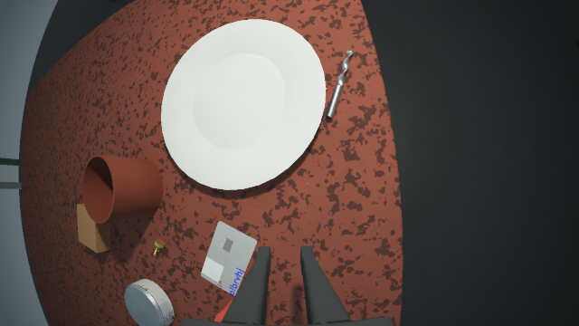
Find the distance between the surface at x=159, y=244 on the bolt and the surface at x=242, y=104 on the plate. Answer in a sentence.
Measured in 3D, the distance from the surface at x=159, y=244 on the bolt to the surface at x=242, y=104 on the plate is 21.8 centimetres.
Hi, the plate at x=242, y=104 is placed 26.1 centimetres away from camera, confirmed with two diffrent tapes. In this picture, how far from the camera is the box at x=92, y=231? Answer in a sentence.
Relative to the camera, the box at x=92, y=231 sits at a depth of 27.4 centimetres.
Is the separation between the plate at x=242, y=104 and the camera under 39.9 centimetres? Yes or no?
yes
